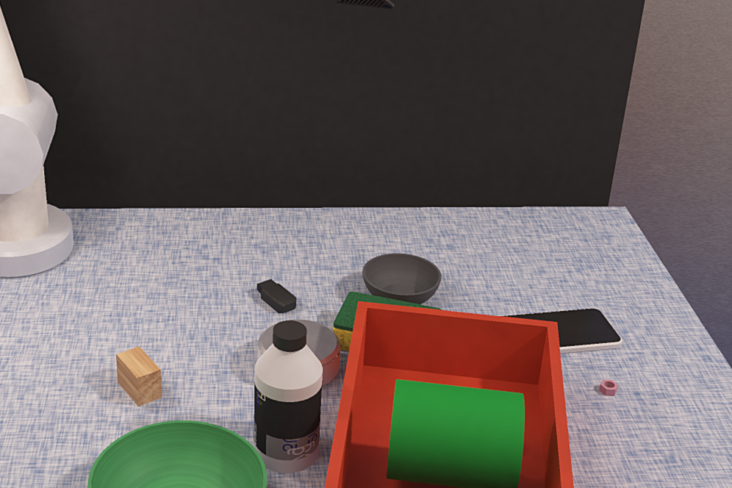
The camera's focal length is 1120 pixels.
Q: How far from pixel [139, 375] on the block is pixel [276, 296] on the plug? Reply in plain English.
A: About 221 mm, straight-line.
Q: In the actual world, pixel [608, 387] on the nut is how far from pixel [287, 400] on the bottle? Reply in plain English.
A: Just about 359 mm.
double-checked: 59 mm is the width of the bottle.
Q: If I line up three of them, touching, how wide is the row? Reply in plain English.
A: That would be 177 mm.
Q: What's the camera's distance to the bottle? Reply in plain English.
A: It's 988 mm away.
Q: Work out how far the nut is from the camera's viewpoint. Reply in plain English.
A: 1137 mm from the camera.
